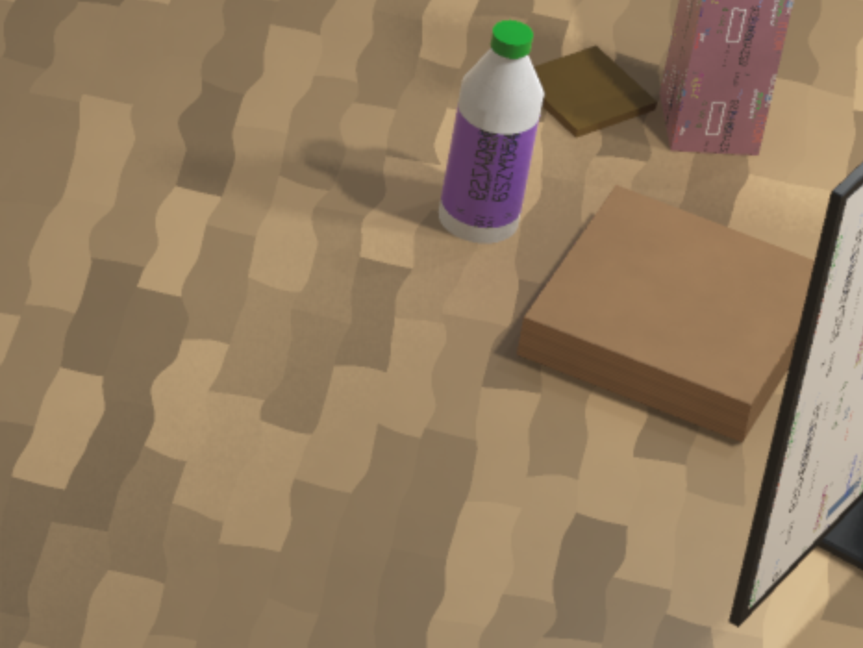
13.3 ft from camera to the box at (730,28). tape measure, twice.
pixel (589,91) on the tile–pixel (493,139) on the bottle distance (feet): 0.8
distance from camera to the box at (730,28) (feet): 13.3
